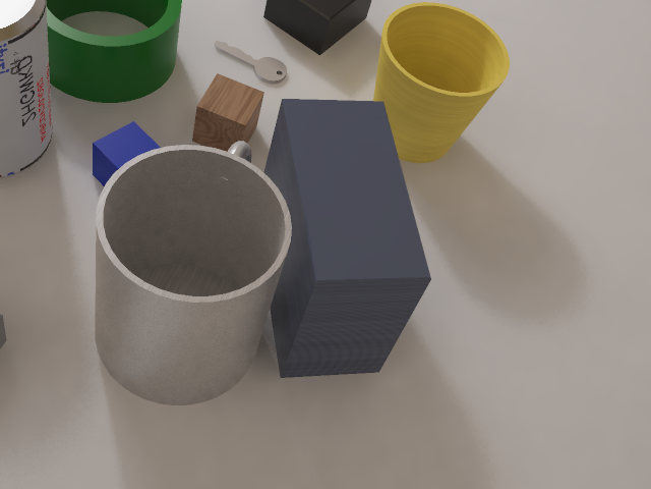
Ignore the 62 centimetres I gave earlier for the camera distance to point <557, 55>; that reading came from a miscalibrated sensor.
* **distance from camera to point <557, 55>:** 69 centimetres
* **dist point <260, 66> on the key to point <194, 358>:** 26 centimetres
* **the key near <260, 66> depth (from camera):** 61 centimetres
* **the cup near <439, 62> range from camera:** 60 centimetres
